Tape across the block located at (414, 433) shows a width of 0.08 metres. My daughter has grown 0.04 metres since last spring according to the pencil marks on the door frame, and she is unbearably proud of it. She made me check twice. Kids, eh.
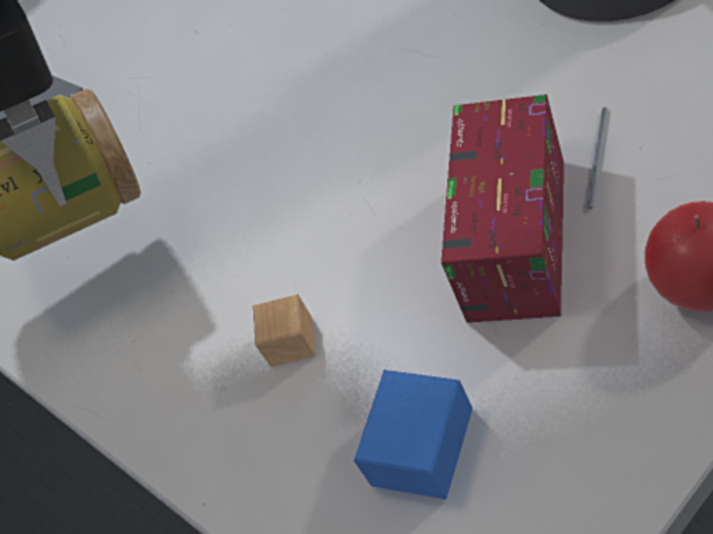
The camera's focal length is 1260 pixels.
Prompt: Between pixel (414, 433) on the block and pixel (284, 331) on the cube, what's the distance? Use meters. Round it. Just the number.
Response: 0.17

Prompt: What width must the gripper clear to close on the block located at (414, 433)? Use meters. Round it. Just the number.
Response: 0.08

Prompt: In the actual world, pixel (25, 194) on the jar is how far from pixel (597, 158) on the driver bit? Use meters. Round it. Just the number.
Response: 0.5

